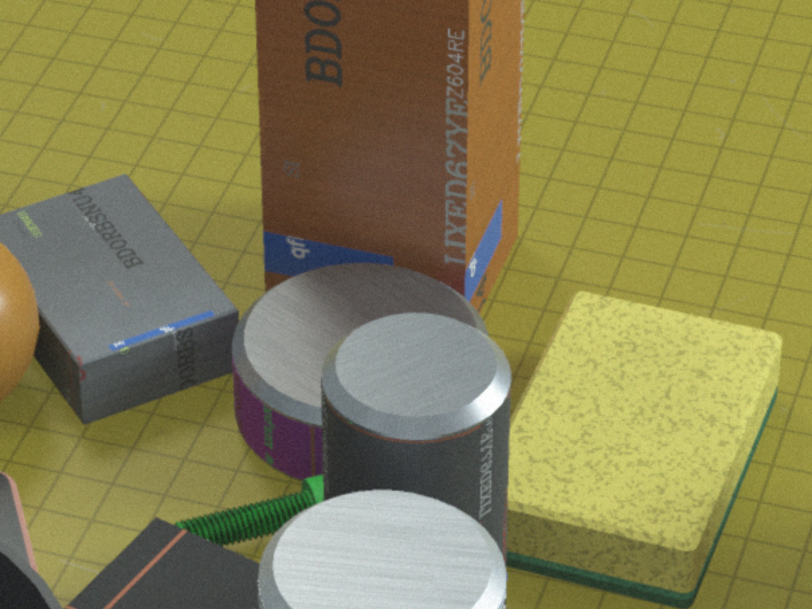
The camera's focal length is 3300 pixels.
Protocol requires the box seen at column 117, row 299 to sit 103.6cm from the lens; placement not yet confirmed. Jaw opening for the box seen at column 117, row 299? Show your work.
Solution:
Depth ≈ 112.2 cm
Opposite edges: (38, 328), (192, 256)
Size in the image = √((192 - 38)² + (328 - 256)²) = 170 px
True size = depth × size in the image / focal length = 112.2 × 170 / 3300 = 5.8 cm
